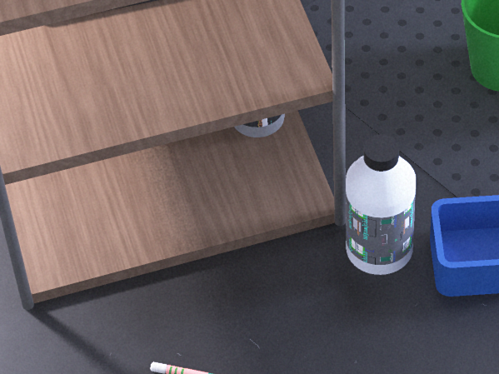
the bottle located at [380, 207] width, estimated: 0.06 m
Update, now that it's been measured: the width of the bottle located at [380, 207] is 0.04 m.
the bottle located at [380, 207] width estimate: 0.04 m
